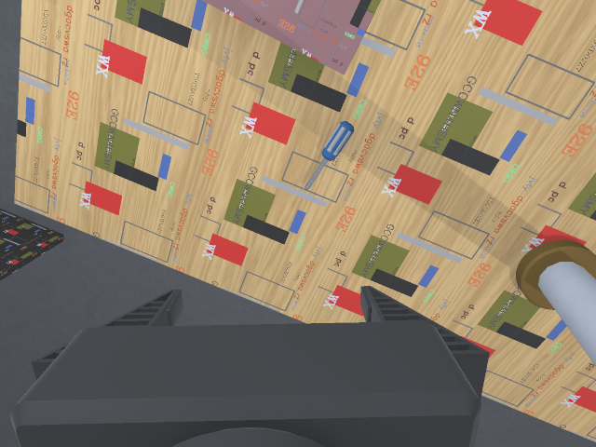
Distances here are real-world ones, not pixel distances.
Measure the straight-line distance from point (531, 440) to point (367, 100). 186.1 cm
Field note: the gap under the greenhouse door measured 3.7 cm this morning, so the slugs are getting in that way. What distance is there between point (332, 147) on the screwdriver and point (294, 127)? 5.4 cm
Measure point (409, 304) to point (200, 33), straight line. 43 cm
